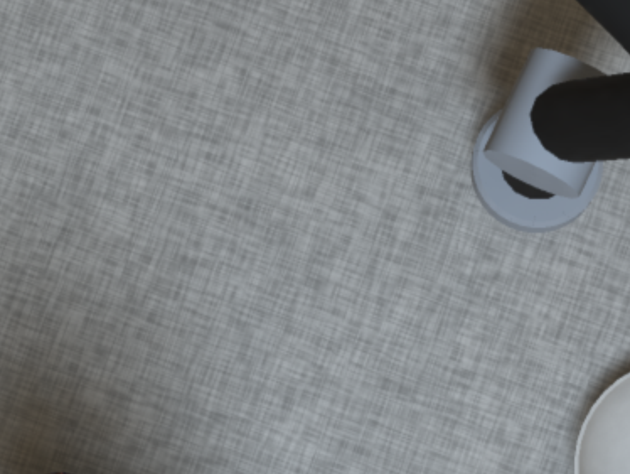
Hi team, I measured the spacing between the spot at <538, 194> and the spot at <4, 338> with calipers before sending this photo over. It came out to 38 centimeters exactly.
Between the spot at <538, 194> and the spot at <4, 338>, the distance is 38 centimeters.
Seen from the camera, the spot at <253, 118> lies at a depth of 253 centimeters.
